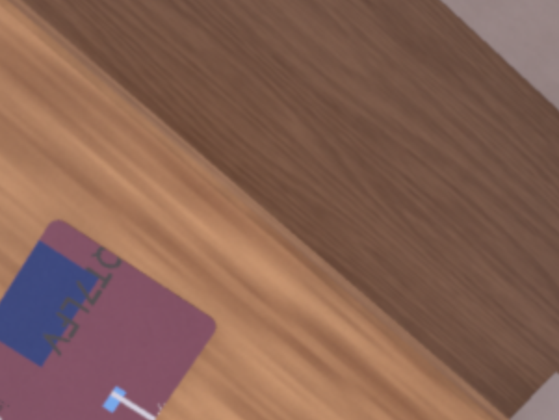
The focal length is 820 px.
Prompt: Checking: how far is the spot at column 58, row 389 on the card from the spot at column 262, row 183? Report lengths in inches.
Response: Approximately 31 inches.

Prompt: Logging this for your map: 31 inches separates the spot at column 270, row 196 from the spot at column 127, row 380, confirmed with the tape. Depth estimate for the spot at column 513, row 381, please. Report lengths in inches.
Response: 41.1 inches.

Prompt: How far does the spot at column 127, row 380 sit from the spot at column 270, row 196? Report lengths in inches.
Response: Based on your figure, 31 inches.

